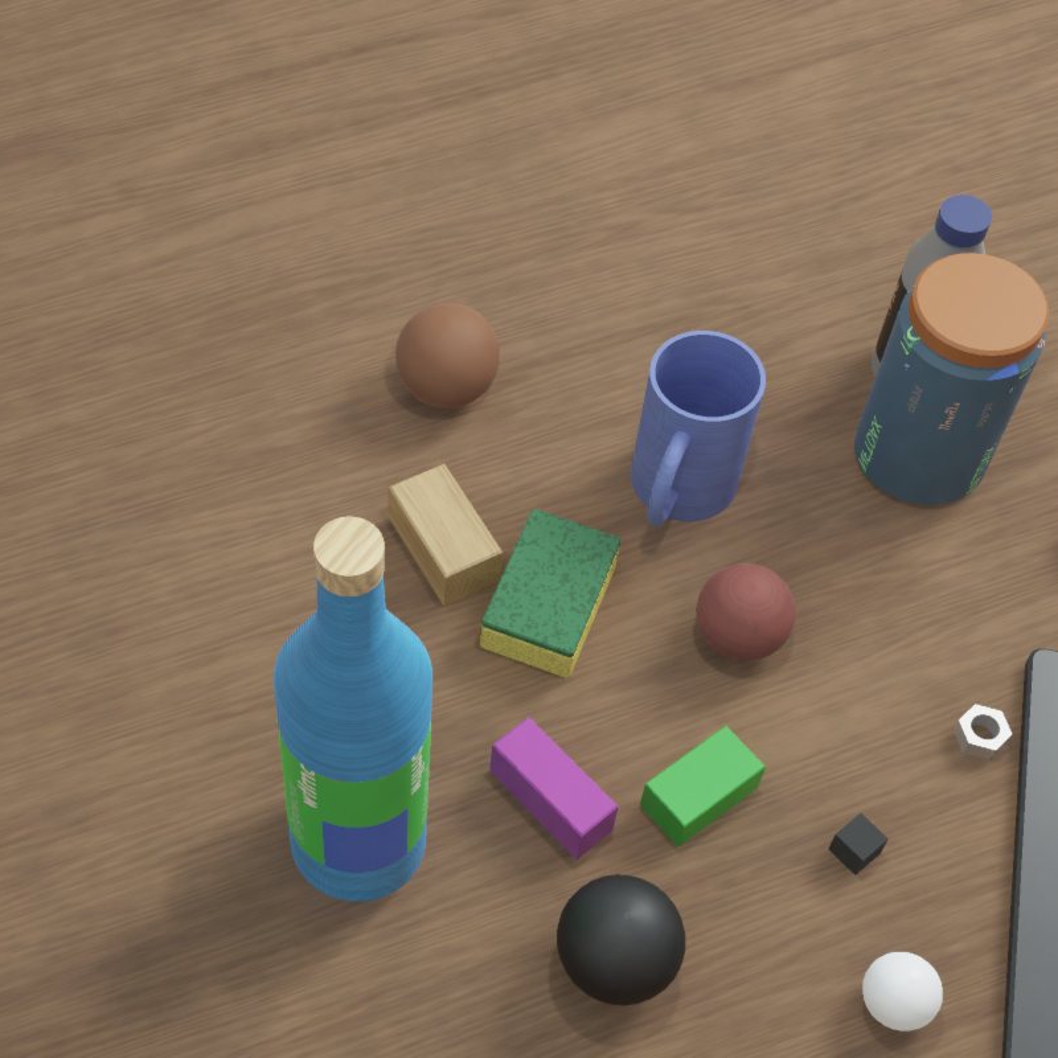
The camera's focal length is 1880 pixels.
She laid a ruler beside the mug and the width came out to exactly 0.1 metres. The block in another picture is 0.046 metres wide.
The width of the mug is 0.1 metres.
